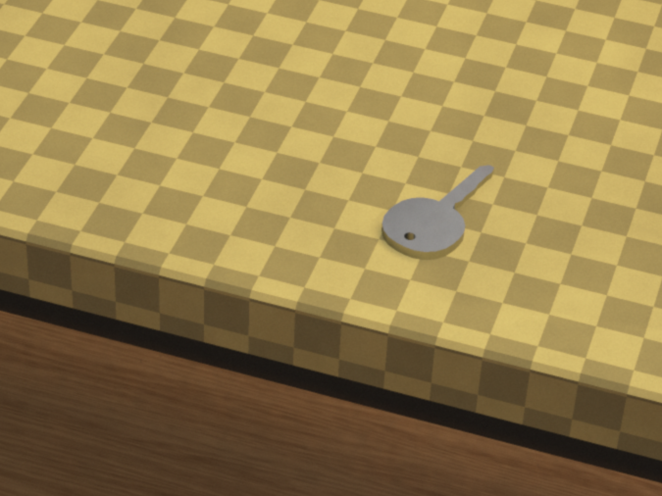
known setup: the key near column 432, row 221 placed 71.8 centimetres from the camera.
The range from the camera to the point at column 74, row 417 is 173.7 centimetres.
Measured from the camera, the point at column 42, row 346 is 179.8 centimetres away.
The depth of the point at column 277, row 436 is 172.9 centimetres.
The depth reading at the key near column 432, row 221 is 71.8 centimetres.
